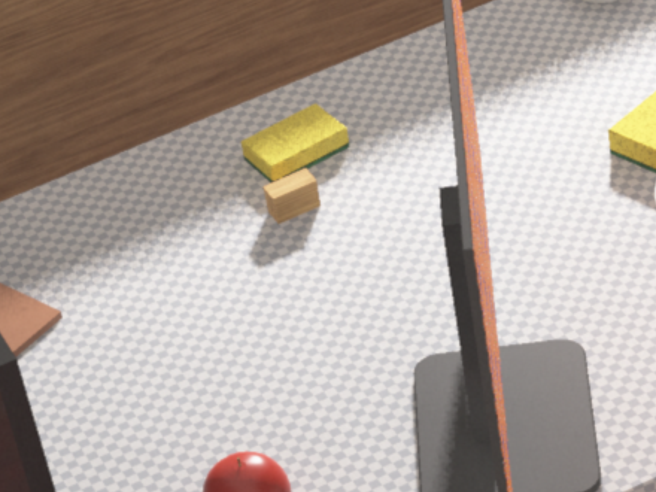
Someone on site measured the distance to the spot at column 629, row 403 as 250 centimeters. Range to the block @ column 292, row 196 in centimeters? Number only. 276
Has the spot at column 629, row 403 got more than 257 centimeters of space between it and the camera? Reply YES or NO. NO.
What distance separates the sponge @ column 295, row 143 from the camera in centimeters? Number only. 283
